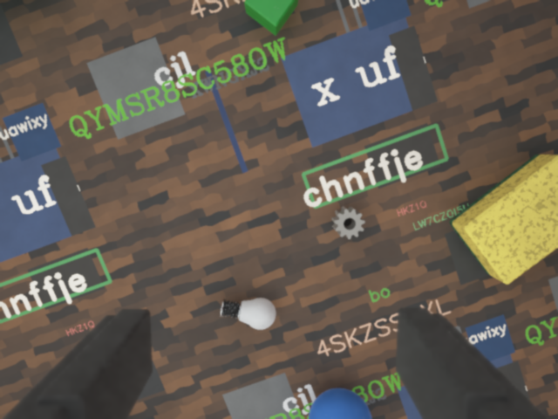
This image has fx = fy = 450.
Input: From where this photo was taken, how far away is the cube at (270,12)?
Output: 0.352 meters.
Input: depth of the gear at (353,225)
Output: 0.395 meters.
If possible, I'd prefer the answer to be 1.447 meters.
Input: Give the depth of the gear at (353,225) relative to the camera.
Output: 0.395 meters.
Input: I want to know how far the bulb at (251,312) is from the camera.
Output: 0.391 meters.
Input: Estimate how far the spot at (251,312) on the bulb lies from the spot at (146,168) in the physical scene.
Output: 0.157 meters.
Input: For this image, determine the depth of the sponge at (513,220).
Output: 0.373 meters.
